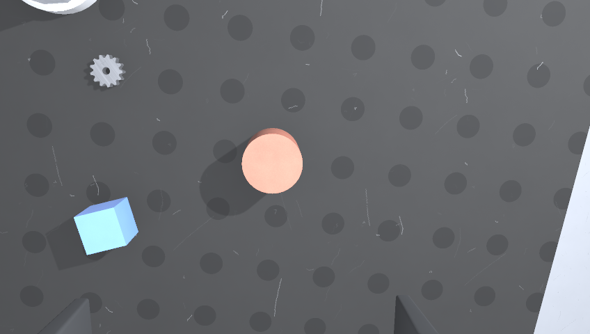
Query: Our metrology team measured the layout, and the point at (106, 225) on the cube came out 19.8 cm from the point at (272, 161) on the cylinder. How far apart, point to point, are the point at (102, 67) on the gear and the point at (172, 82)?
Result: 7.6 cm
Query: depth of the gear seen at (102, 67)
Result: 49.3 cm
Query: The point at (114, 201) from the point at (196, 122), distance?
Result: 13.4 cm
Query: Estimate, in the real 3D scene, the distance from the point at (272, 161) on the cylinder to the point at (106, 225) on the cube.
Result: 19.8 cm
